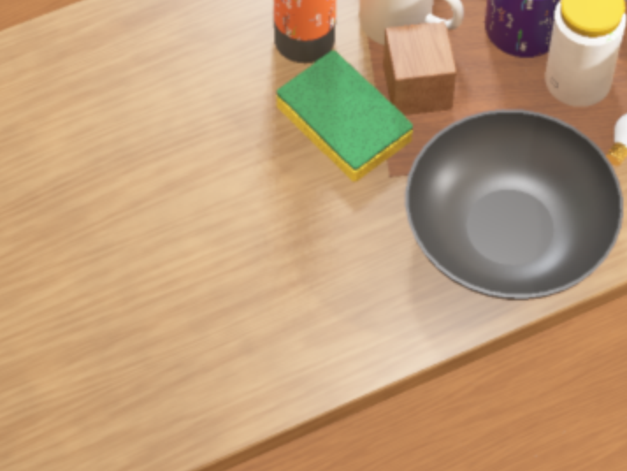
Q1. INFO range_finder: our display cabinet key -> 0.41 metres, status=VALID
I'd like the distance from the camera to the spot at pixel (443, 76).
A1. 2.14 metres

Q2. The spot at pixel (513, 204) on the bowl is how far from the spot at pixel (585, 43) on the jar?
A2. 0.16 metres

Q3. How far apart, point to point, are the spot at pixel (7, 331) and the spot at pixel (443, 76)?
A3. 0.46 metres

